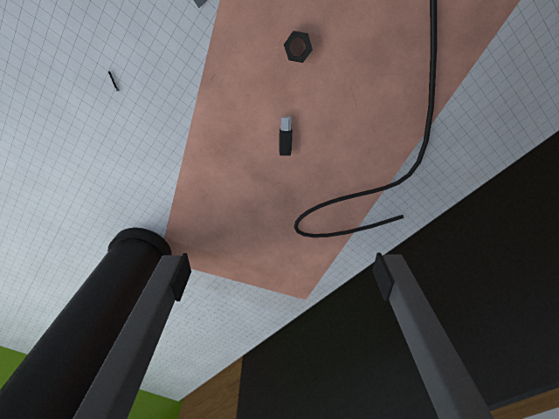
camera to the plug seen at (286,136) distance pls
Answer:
31.4 cm
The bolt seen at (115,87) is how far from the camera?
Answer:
29.2 cm
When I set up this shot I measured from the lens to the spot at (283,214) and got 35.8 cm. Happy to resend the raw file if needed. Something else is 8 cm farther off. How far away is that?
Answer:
43.8 cm
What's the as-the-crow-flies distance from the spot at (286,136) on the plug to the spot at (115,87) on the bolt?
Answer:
18.1 cm
